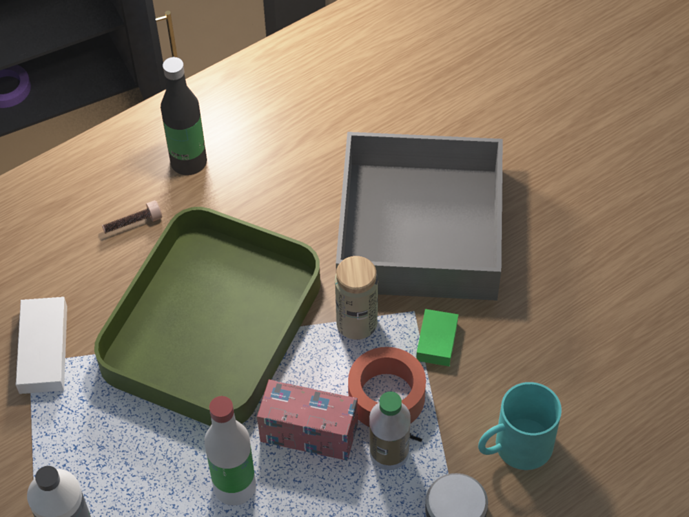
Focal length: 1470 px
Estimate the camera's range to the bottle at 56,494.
roughly 190 centimeters
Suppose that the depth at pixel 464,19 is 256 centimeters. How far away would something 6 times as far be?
1536 centimeters
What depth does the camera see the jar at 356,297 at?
roughly 209 centimeters
